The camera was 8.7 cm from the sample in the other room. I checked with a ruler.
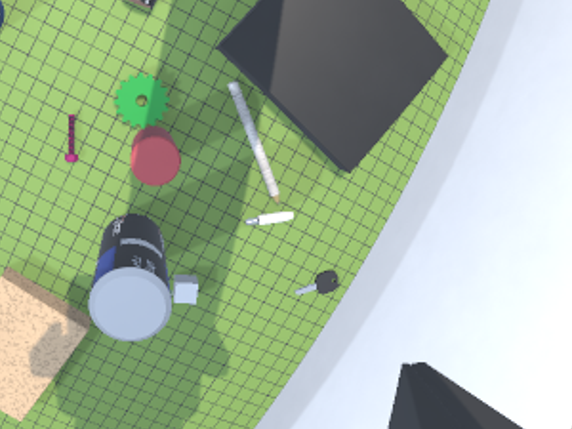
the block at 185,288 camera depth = 45 cm
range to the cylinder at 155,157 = 36 cm
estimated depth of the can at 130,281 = 31 cm
